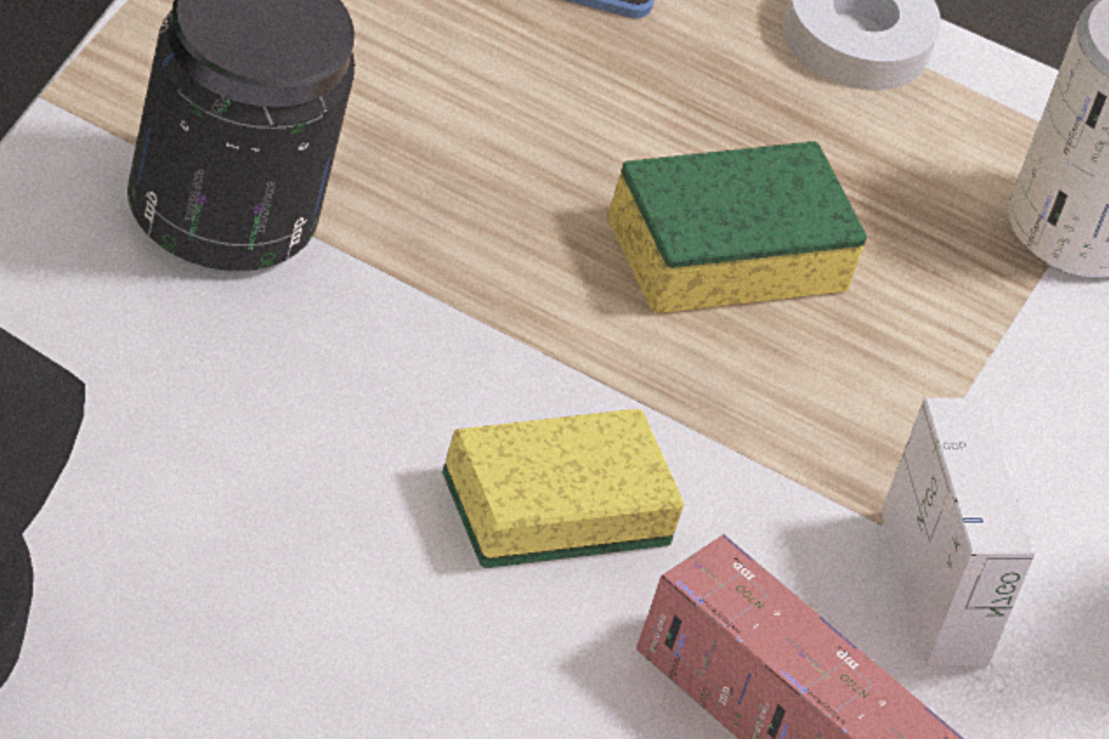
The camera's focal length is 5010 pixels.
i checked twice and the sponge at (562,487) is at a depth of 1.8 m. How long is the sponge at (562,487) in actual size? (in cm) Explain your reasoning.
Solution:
Depth = 180.0 cm, as given
Opposite edges: (453, 500), (670, 474)
Span in pixels = sqrt((670 - 453)^2 + (500 - 474)^2) = 219 px
True span = depth * span in pixels / focal length = 180.0 * 219 / 5010 = 7.9 cm
